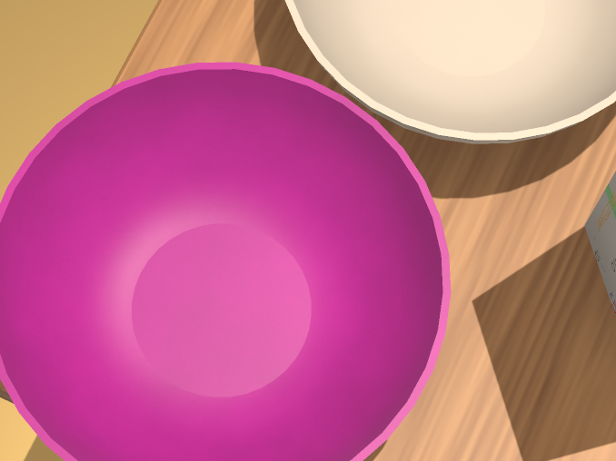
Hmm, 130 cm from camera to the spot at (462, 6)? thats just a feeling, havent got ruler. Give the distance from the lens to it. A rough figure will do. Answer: 68 cm
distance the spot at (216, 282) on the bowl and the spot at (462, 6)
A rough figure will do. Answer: 16 cm
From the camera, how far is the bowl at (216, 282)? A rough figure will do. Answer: 64 cm
